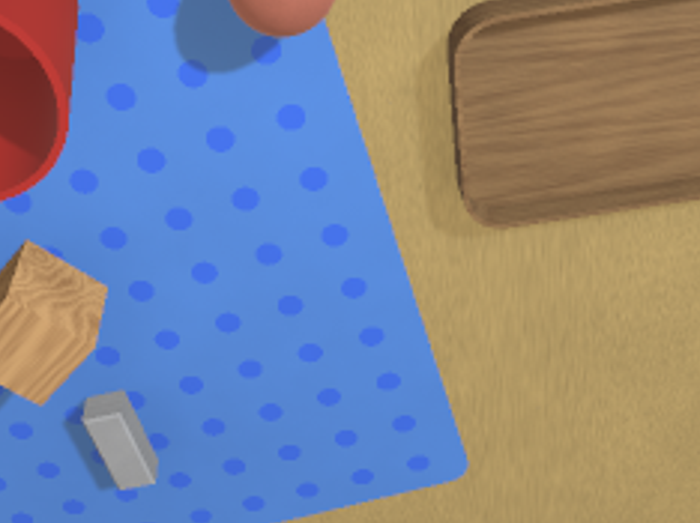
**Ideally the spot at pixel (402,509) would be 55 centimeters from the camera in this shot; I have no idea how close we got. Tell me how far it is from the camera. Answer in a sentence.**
The camera is 53 centimeters from the spot at pixel (402,509).

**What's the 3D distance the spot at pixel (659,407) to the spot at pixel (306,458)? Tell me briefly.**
~18 centimeters

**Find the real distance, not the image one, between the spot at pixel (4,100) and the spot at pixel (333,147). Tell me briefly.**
~13.1 centimeters

